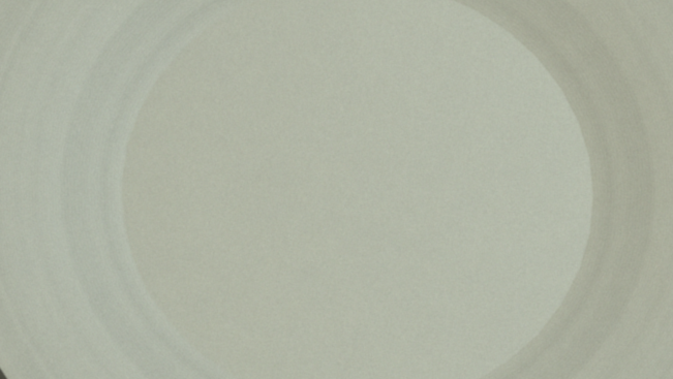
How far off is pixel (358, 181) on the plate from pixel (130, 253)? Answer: Approximately 0.07 m.
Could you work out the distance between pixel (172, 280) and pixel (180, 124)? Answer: My estimate is 0.05 m.
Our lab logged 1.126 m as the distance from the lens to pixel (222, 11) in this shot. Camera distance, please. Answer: 1.126 m.
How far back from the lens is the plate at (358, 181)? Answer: The camera is 1.104 m from the plate at (358, 181).
